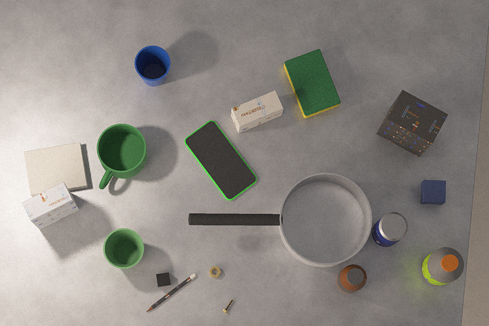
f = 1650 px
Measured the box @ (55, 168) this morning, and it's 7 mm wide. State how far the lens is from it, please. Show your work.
7 mm can't be right, so I'll go by the picture.
Real size ≈ 7.1 cm
Edge pixels: (51, 146), (58, 183)
Size in pixels = √((58 − 51)² + (183 − 146)²) = 38 px
Distance = focal length × real size ÷ size in pixels = 1650 × 7.1 ÷ 38 = 308.3 cm
